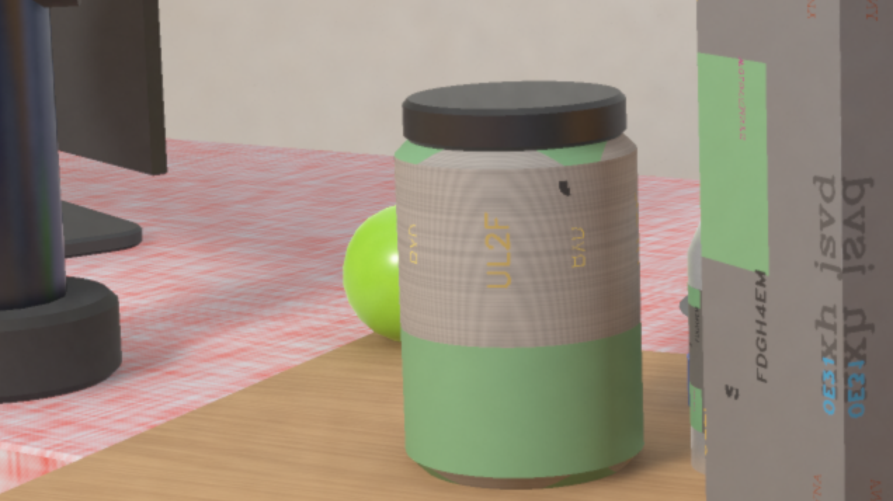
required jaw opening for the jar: 84 mm
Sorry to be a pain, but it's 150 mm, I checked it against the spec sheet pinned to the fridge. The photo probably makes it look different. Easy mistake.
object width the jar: 150 mm
